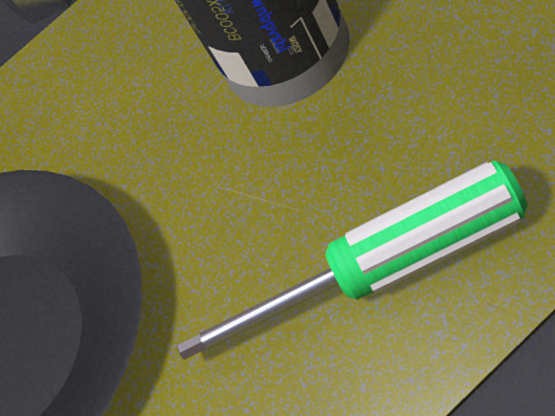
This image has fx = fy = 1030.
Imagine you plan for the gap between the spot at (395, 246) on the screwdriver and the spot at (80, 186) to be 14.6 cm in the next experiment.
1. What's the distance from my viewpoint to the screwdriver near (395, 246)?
~36.8 cm
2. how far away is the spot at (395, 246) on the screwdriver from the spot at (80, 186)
~14.8 cm
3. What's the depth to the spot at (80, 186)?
~44.2 cm
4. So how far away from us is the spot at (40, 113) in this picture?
~50.3 cm
